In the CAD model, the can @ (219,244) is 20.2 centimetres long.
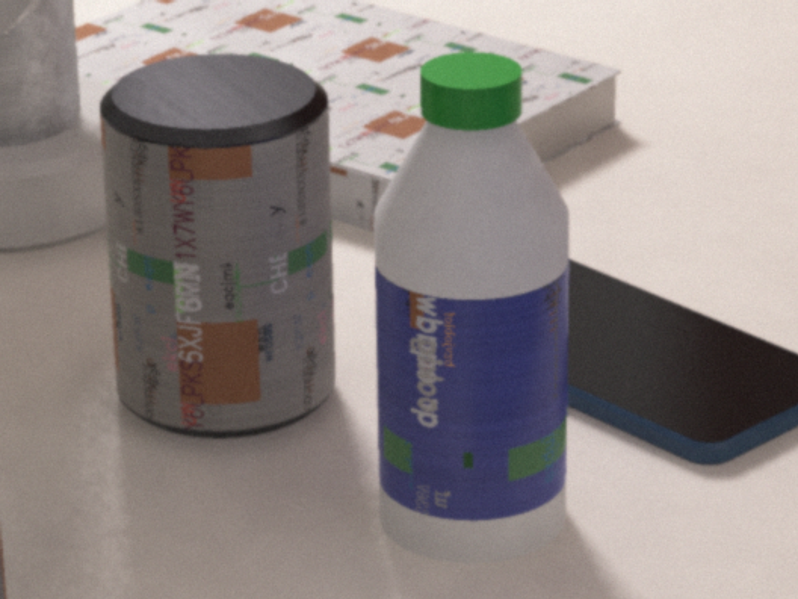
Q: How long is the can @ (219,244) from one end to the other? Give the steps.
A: Actual size = 20.2 cm (given)
There's nothing to calculate: the length is 20.2 cm.
